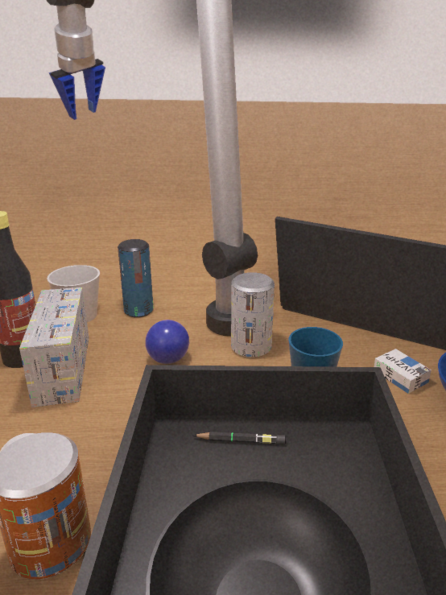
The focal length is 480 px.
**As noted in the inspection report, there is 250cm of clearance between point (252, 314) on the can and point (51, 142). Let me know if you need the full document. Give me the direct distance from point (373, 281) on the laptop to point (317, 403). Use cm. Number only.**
28.3

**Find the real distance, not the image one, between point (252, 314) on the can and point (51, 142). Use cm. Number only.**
250

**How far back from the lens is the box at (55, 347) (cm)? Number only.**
75.1

